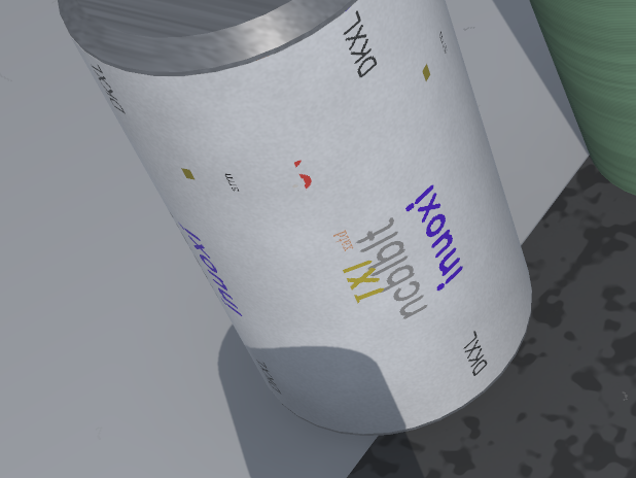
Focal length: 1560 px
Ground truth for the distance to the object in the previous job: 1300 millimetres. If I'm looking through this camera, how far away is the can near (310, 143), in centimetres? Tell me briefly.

27.3 centimetres, roughly.

